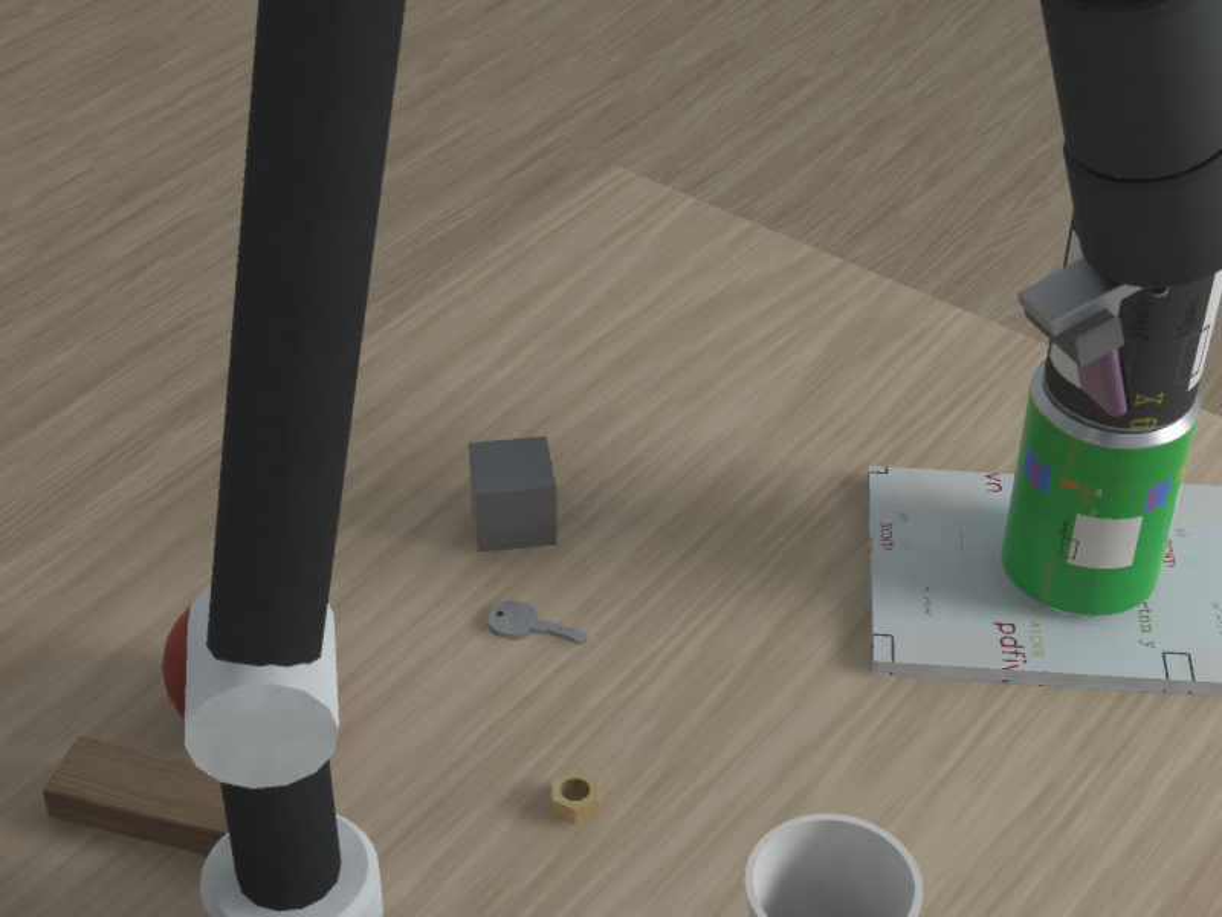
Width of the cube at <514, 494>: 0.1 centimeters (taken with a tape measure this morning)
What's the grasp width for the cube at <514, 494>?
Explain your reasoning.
0.1 centimeters can't be right, so I'll go by the picture.
Distance from the camera ≈ 98.7 cm
Opposite edges: (470, 497), (554, 490)
Span in pixels = √((554 - 470)² + (497 - 490)²) = 84 px
Focal length ≈ 2070 px
Real span = distance from the camera × span in pixels / focal length = 98.7 × 84 / 2070 = 4.0 cm
